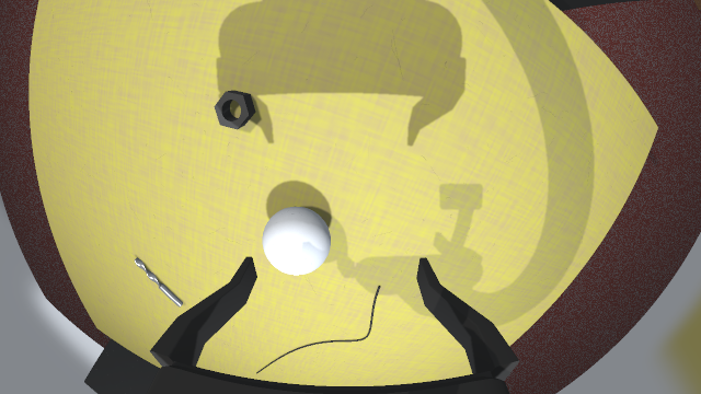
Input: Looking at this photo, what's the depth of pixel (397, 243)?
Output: 287 millimetres
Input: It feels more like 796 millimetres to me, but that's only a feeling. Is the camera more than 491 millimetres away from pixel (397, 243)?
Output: no
